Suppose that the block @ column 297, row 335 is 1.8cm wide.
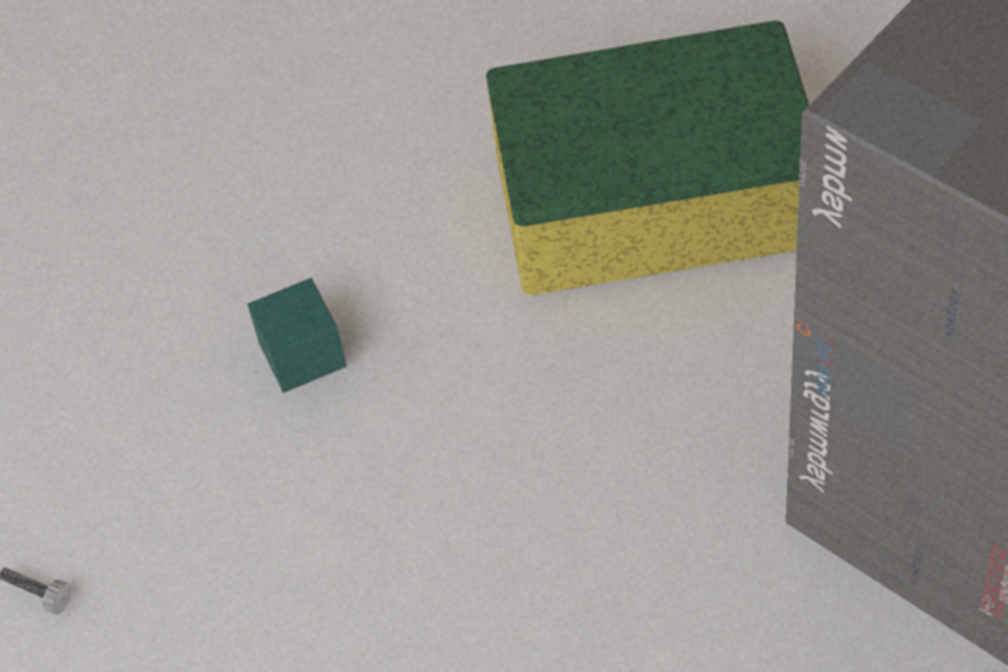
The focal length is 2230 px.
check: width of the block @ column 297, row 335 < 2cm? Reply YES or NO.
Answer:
YES.
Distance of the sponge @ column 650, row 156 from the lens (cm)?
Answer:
51.9
